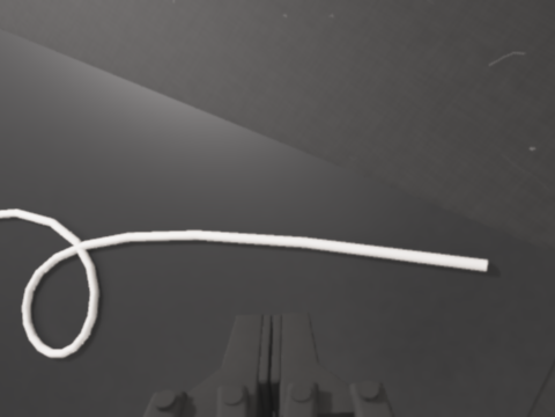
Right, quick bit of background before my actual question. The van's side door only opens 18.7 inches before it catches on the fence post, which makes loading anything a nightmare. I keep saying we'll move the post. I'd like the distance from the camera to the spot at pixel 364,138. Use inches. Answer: 9.2 inches
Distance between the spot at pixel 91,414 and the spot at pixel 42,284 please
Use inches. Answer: 3.9 inches
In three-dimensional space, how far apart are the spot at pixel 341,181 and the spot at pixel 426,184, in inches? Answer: 1.7 inches
